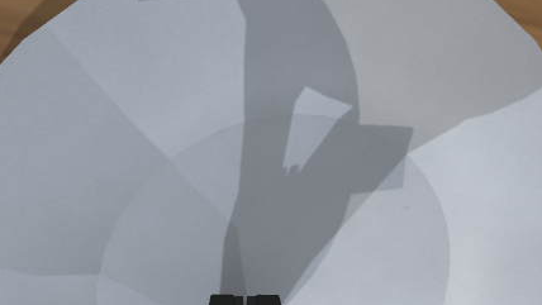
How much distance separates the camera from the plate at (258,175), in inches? 4.1
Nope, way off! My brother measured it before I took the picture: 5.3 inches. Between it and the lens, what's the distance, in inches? 5.3
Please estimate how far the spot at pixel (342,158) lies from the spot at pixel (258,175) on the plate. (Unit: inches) 1.1
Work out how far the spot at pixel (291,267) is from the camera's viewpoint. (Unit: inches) 5.7
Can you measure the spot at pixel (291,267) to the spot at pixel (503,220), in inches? 3
